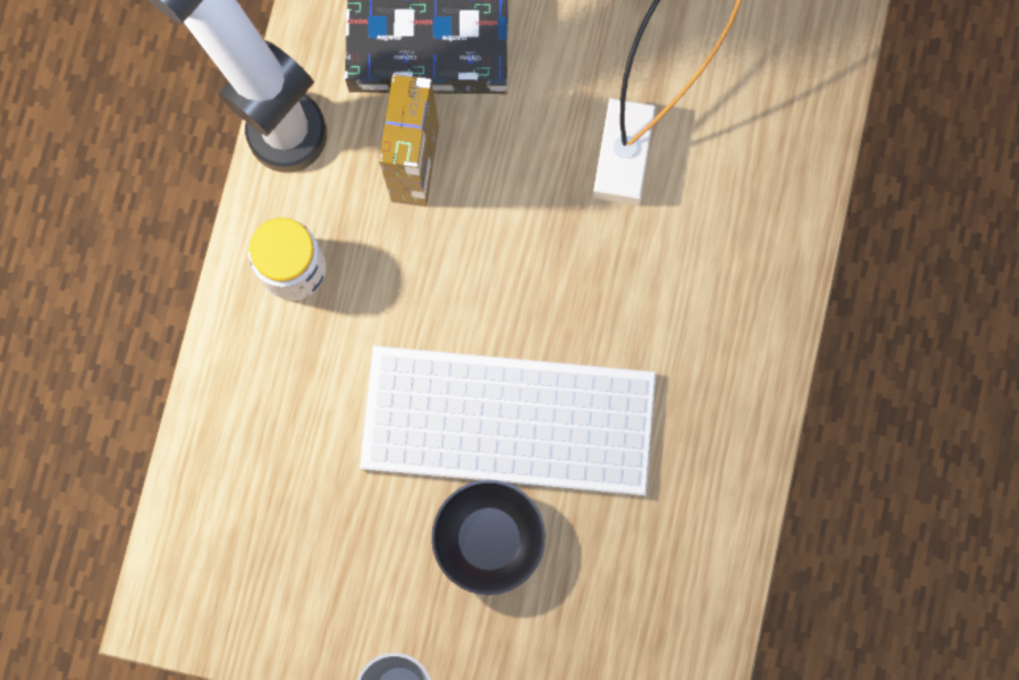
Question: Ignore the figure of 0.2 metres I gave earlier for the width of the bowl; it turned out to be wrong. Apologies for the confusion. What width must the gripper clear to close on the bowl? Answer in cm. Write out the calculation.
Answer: Distance from the camera ≈ 218.7 cm
Edges: (431, 537), (545, 537)
Size in pixels = 545 − 431 = 114 px
Focal length ≈ 2110 px
Physical size = distance from the camera × size in pixels ÷ focal length = 218.7 × 114 ÷ 2110 = 11.8 cm
